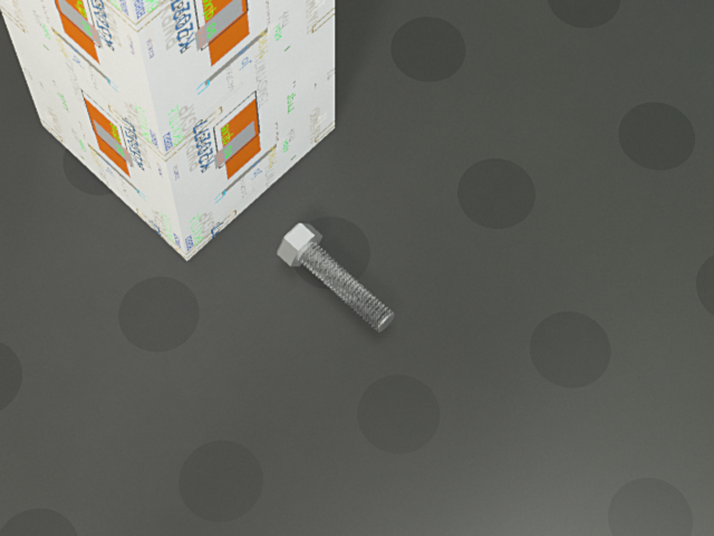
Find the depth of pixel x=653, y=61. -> 53.8 cm
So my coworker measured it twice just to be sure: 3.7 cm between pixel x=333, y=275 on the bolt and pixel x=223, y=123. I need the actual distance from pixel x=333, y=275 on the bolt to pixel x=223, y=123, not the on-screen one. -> 3.7 cm
